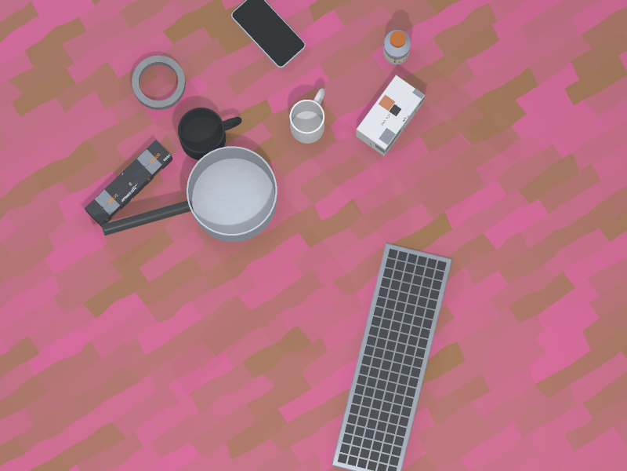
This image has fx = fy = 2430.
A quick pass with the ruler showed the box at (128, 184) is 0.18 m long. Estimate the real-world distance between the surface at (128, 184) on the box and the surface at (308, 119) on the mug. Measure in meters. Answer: I get 0.35 m.
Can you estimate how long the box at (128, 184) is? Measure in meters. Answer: It's 0.18 m, as stated.
